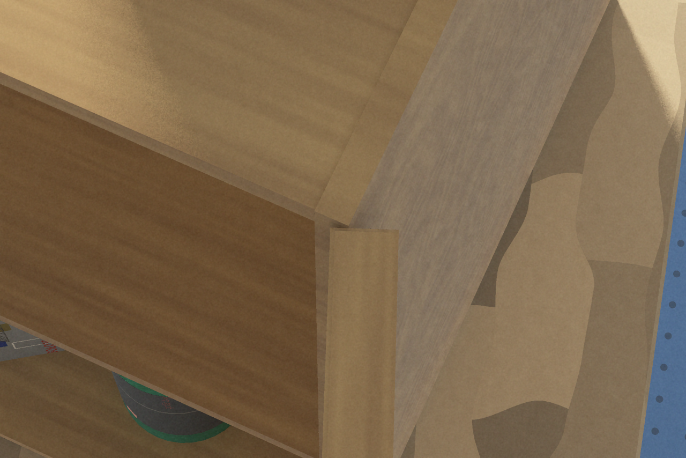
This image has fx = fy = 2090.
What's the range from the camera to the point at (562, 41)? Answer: I'd estimate 787 millimetres.
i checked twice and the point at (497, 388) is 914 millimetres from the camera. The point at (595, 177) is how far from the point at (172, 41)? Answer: 530 millimetres
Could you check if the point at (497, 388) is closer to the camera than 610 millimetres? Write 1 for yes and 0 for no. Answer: 0
